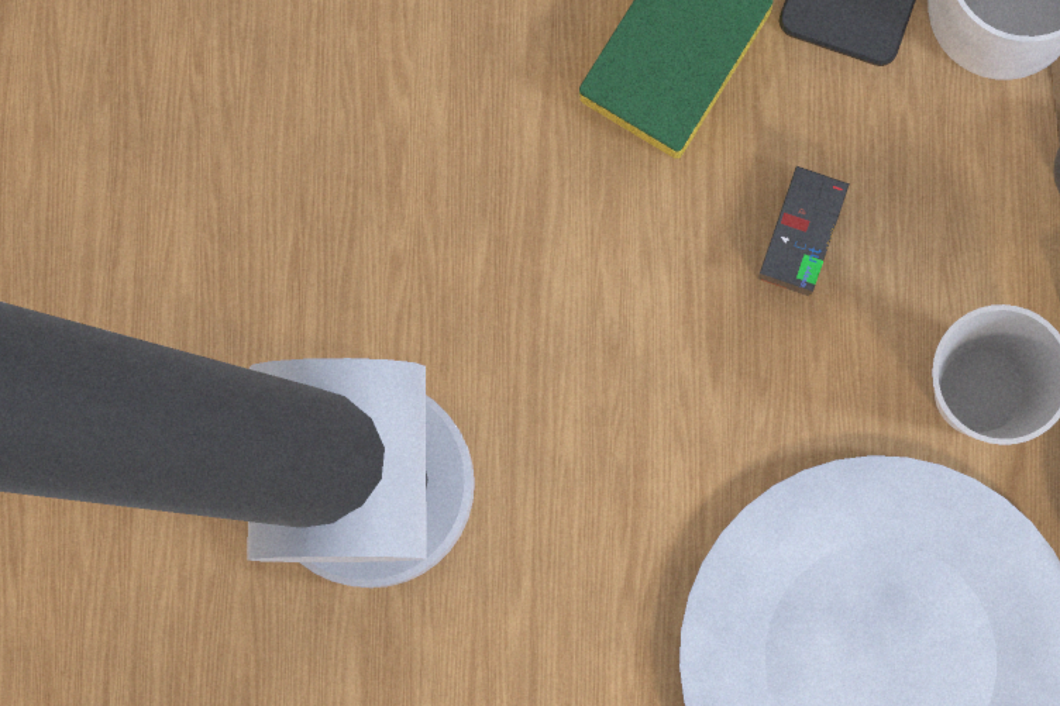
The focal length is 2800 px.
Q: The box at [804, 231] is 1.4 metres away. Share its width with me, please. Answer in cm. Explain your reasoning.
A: Depth = 140.0 cm (as stated)
Opposite edges: (776, 222), (830, 240)
Span in the image = sqrt((830 - 776)**2 + (240 - 222)**2) = 57 px
True span = depth * span in the image / focal length = 140.0 * 57 / 2800 = 2.9 cm
